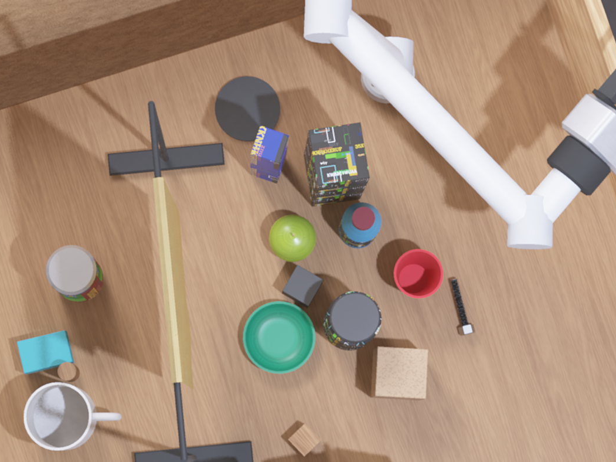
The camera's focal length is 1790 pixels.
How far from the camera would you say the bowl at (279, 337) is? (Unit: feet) 8.1 feet
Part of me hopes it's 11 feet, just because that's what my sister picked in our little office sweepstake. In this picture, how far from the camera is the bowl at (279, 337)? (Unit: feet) 8.1 feet
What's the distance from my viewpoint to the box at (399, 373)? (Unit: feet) 7.8 feet
